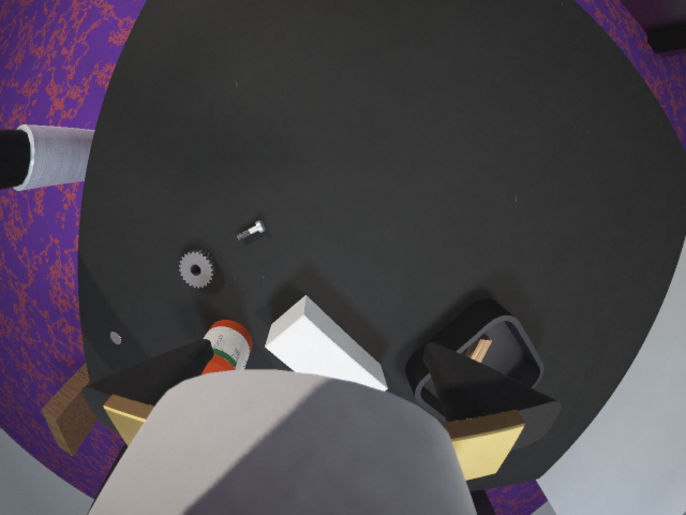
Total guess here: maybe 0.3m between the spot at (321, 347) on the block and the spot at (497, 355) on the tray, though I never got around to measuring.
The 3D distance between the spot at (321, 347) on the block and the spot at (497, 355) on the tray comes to 0.241m.
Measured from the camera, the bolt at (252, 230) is 0.255m away.
